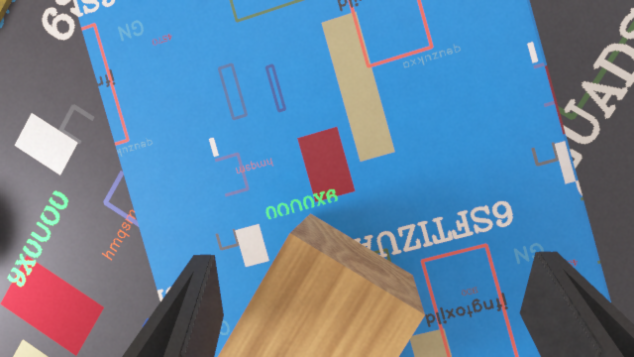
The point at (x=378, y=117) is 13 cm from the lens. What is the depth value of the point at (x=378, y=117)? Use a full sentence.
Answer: Along the camera's viewing axis, the point at (x=378, y=117) is 13 cm out.
